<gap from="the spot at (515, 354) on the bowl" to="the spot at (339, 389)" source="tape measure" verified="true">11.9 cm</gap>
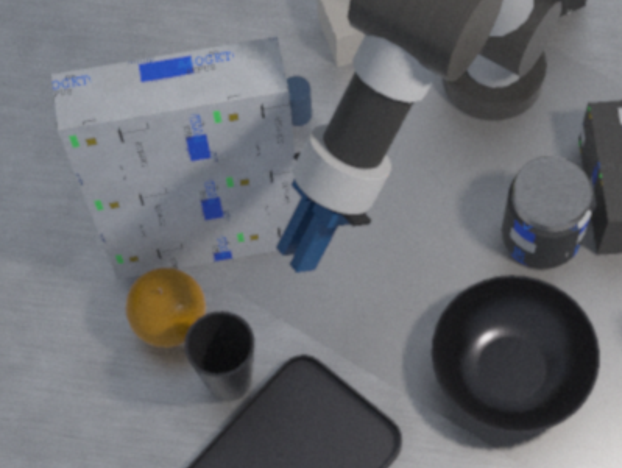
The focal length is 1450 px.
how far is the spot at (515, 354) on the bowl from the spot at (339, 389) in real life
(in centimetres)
11.9

